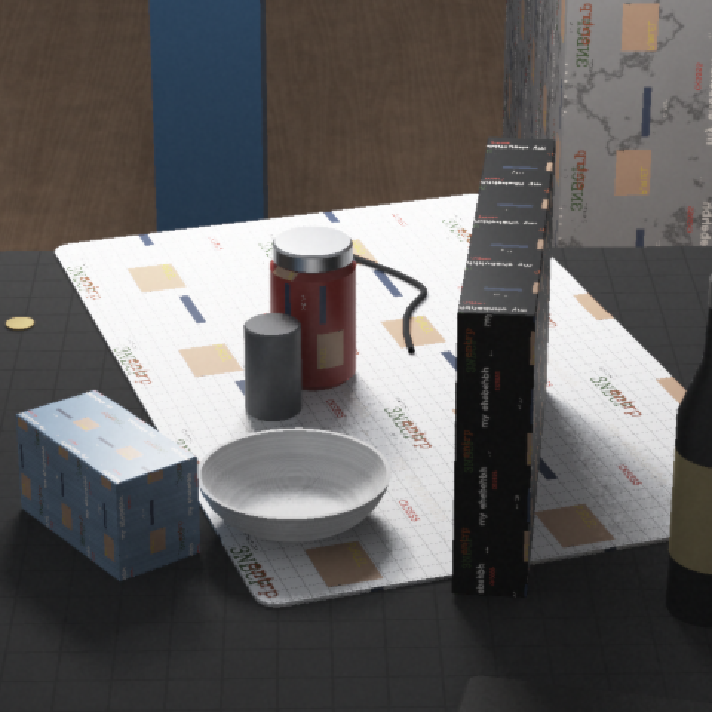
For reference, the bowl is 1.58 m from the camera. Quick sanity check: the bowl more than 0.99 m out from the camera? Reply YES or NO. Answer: YES
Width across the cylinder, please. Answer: approx. 0.03 m
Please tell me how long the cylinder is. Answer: approx. 0.07 m
